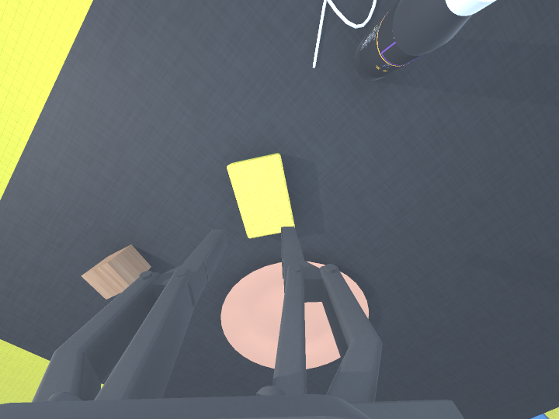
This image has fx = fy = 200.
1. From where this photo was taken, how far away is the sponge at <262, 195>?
24.5 cm.
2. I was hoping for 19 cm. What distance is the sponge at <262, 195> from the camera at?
24.5 cm.
